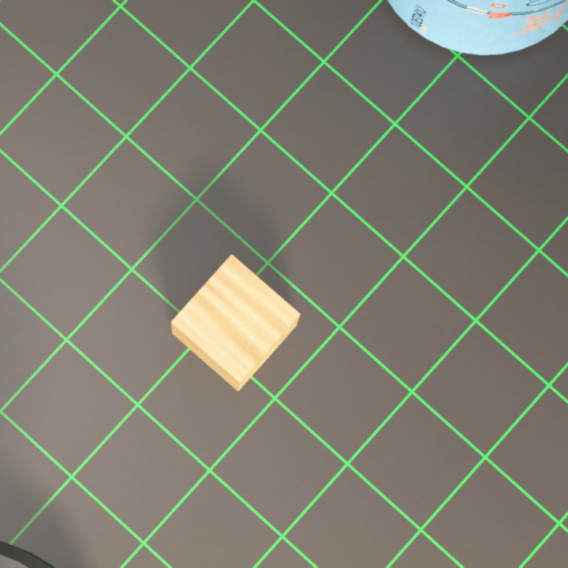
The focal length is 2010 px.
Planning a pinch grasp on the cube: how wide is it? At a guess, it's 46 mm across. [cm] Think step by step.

Distance ≈ 69.6 cm
Endpoints: (198, 290), (270, 353)
Apparent span = √((270 - 198)² + (353 - 290)²) = 96 px
True span = distance · apparent span / focal length = 69.6 · 96 / 2010 = 3.3 cm
